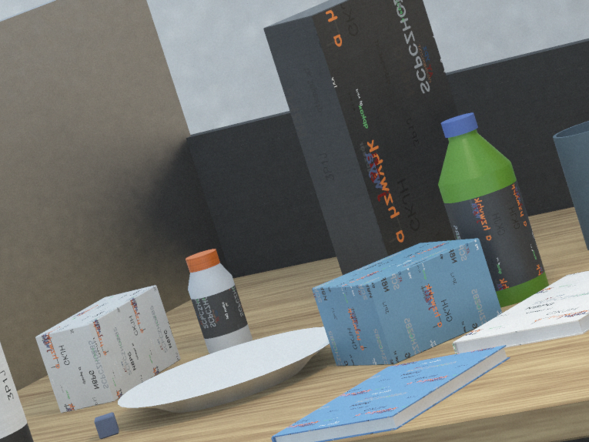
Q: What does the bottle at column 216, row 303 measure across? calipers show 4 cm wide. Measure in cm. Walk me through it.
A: Physical size ~ 4.0 cm (given)
So the width is 4.0 cm.
